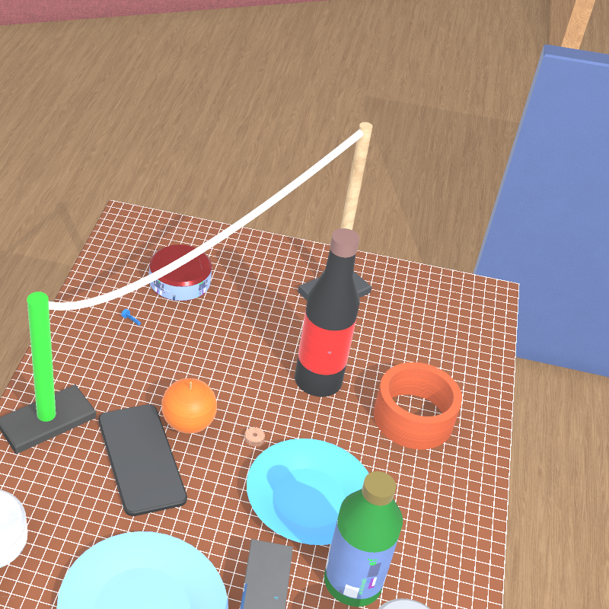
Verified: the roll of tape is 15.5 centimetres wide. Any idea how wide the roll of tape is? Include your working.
True span ≈ 15.5 cm, as given
Answer: 15.5 cm
